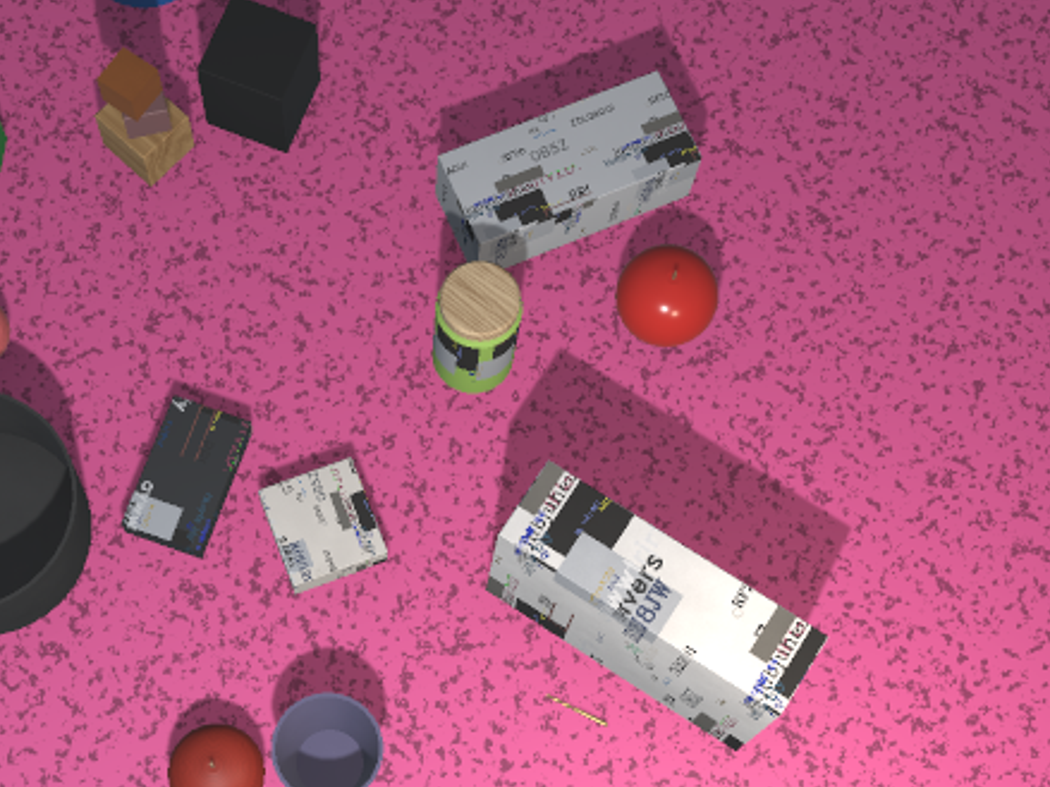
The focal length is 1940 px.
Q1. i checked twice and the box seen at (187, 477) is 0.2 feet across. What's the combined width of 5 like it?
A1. It works out to 1 foot.

